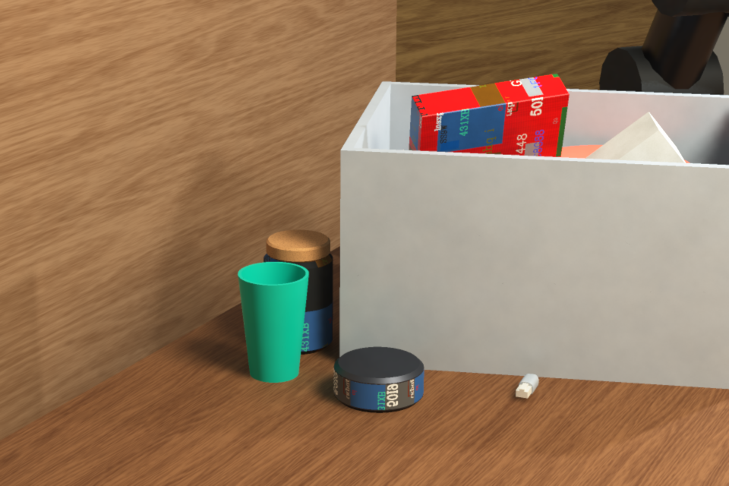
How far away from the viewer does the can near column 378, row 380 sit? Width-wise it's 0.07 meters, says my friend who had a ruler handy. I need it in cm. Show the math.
Real span ≈ 7.0 cm (given)
Endpoints: (334, 380), (423, 380)
Span in pixels = 423 − 334 = 89 px
Focal length ≈ 1640 px
Distance = focal length × real span ÷ span in pixels = 1640 × 7.0 ÷ 89 = 129.0 cm
